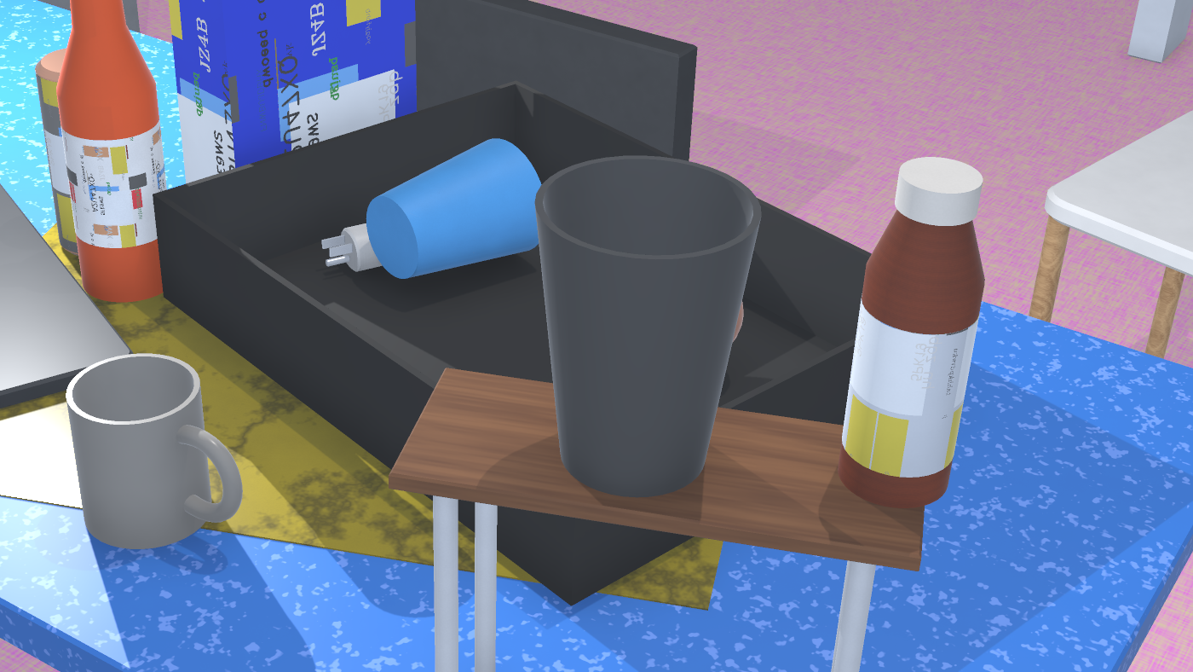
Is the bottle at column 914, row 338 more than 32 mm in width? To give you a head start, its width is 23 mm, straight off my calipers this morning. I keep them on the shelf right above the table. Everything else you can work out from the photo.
No.
